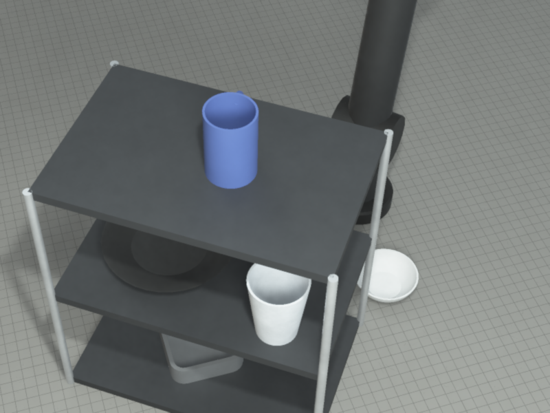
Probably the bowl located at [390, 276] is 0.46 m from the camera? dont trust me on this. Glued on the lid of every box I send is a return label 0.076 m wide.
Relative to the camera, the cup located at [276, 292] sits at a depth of 1.49 m.
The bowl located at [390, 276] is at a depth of 1.87 m.
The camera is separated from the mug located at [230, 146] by 1.32 m.
